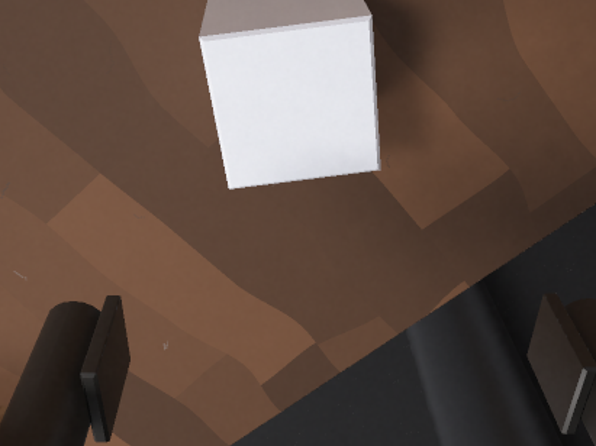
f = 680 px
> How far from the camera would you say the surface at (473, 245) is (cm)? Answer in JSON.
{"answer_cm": 26.1}
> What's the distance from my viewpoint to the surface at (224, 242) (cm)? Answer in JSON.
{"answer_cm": 25.4}
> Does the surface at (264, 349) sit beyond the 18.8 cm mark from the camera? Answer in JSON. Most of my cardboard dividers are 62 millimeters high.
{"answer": true}
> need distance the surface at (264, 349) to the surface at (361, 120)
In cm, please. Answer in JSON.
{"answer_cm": 13}
